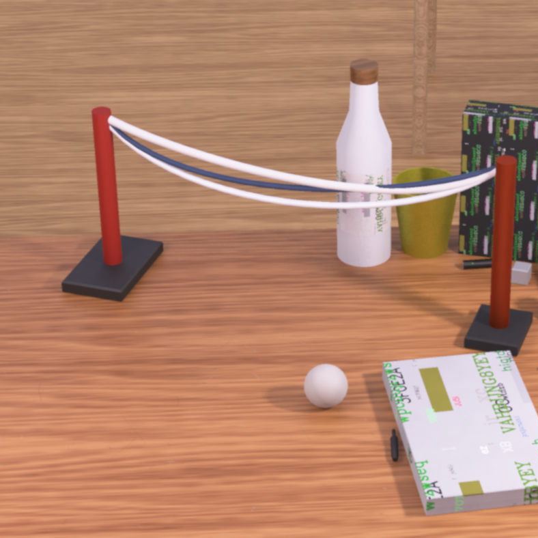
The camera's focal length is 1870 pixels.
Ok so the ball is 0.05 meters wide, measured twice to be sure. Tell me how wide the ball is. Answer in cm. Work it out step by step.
Actual span ~ 5.0 cm (as stated)
Answer: 5.0 cm
